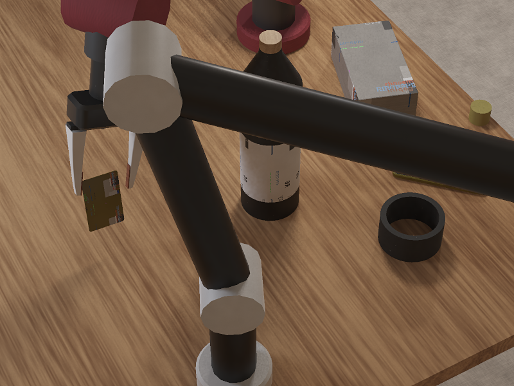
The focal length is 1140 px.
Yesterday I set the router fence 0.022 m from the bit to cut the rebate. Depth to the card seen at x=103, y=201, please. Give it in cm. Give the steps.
Actual size: about 5.2 cm
Opposite edges: (85, 204), (120, 198)
Size in pixels = sqrt((120 - 85)^2 + (204 - 198)^2) = 36 px
Depth = focal length * actual size / size in pixels = 1140 * 5.2 / 36 = 164.7 cm
